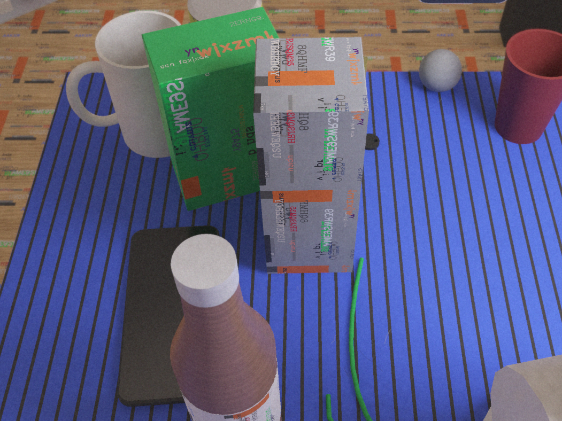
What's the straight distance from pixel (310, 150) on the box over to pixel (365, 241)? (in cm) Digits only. 16.7
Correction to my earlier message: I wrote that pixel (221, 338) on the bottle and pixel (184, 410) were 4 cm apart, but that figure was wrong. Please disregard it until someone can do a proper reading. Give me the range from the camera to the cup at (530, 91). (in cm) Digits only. 59.9
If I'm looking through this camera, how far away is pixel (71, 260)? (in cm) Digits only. 59.7
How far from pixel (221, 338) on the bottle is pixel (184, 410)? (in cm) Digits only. 19
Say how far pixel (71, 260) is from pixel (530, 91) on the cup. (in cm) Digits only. 42.4
